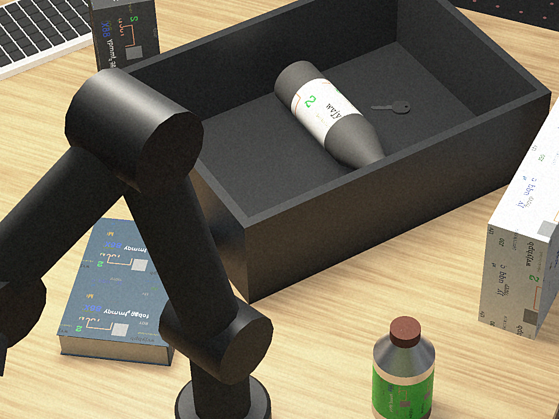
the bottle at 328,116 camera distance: 6 ft
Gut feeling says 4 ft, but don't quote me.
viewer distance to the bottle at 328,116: 6 ft
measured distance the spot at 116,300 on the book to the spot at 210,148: 1 ft
